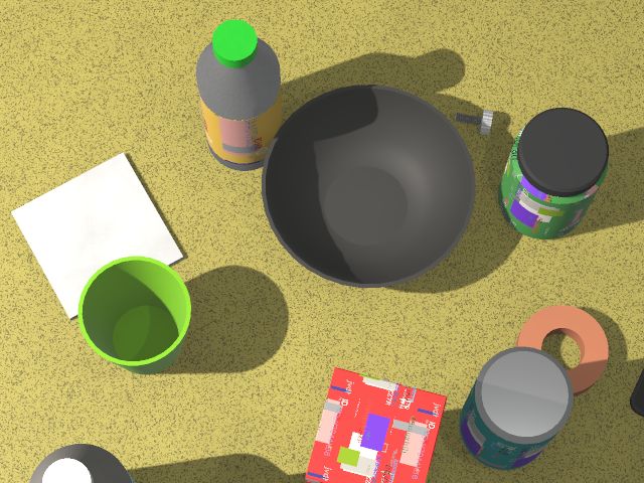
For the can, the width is 0.063 m.
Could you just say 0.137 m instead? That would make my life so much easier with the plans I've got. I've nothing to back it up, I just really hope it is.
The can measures 0.063 m across.
